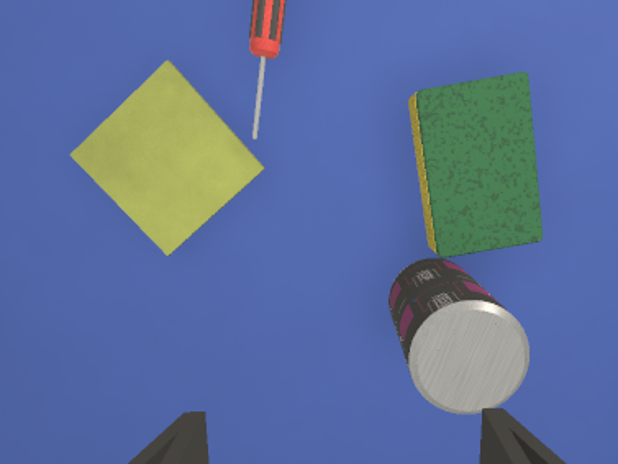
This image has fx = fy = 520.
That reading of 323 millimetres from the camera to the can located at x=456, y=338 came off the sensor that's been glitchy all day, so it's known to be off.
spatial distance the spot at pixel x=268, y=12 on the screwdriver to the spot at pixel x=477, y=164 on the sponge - 168 millimetres
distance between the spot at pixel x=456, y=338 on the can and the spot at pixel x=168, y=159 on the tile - 234 millimetres
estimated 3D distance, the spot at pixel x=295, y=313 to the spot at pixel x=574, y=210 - 223 millimetres
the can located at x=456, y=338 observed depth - 267 millimetres
